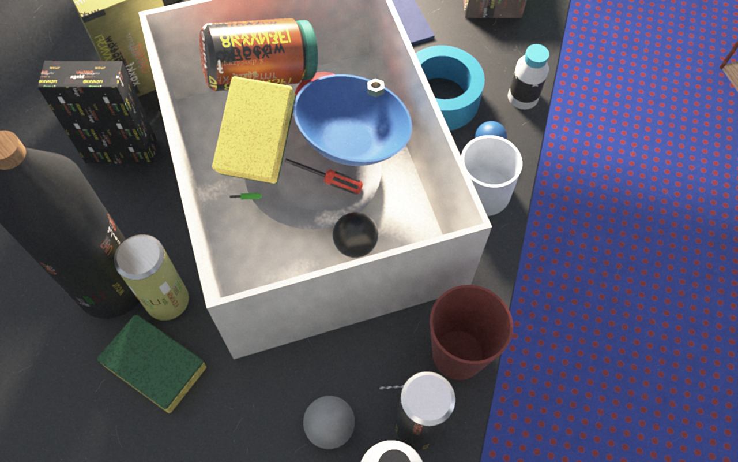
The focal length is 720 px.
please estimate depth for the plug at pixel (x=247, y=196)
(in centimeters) 91.4
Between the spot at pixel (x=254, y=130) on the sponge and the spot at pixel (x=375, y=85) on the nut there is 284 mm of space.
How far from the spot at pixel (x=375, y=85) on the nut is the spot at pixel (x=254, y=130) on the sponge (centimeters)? 28.4
